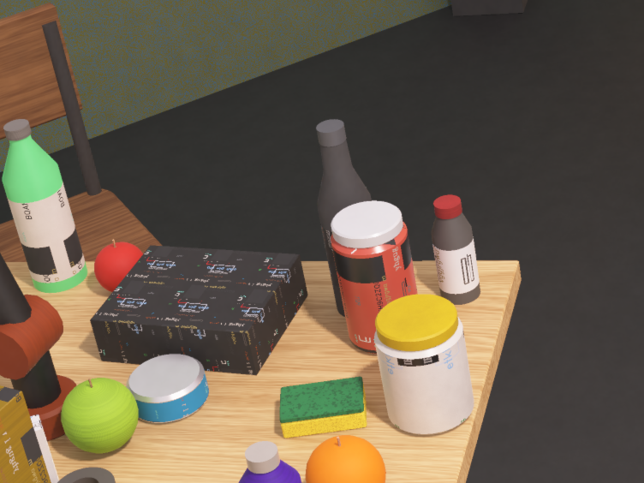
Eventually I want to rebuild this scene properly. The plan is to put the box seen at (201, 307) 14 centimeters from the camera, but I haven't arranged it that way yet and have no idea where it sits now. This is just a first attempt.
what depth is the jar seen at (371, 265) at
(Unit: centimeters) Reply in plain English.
Seen from the camera, the jar seen at (371, 265) lies at a depth of 174 centimeters.
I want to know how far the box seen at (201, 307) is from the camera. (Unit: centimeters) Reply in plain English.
The distance between the lens and the box seen at (201, 307) is 184 centimeters.
